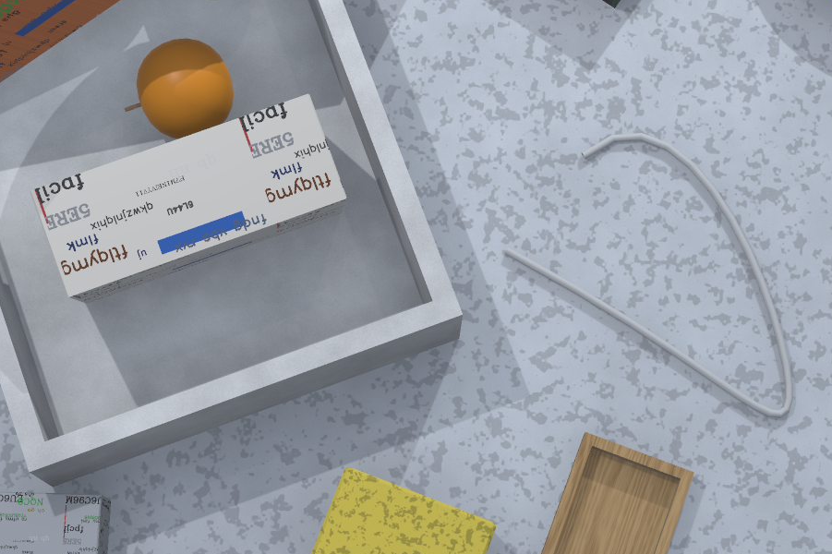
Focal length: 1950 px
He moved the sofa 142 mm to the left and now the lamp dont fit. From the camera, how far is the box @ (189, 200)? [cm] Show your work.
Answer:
Real span ≈ 7.4 cm
Edge pixels: (169, 142), (211, 258)
Span in the image = √((211 − 169)² + (258 − 142)²) = 123 px
Distance from the camera = focal length × real span / span in the image = 1950 × 7.4 / 123 = 117.3 cm
